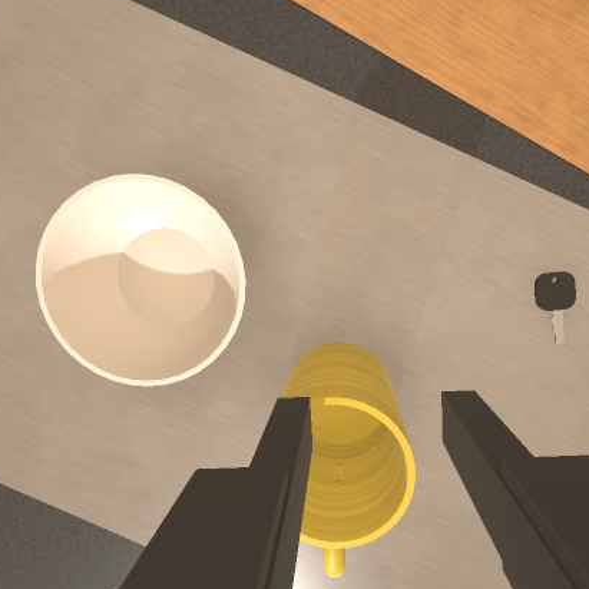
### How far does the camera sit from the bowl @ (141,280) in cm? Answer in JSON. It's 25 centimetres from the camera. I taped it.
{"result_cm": 25}

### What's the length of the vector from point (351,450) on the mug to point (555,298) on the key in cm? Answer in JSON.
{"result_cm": 14.6}

